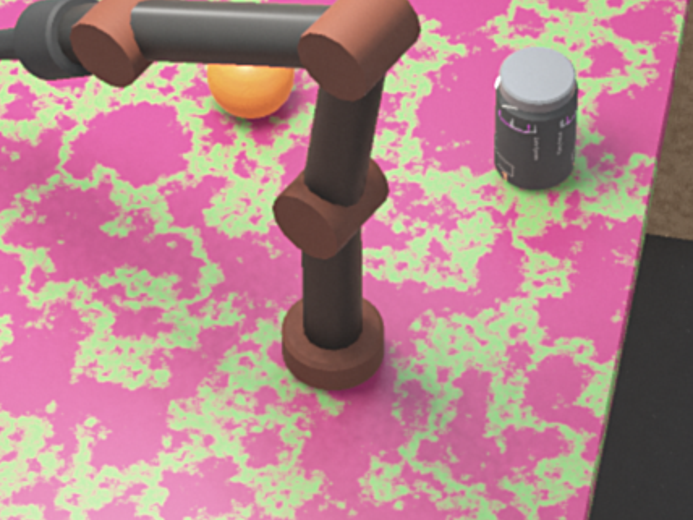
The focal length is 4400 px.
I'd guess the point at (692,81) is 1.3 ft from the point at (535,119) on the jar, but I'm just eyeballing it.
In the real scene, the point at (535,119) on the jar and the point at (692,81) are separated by 3.1 ft, point to point.
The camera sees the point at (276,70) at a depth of 12.4 ft.
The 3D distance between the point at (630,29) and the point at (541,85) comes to 0.7 ft.
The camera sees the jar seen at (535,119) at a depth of 12.1 ft.
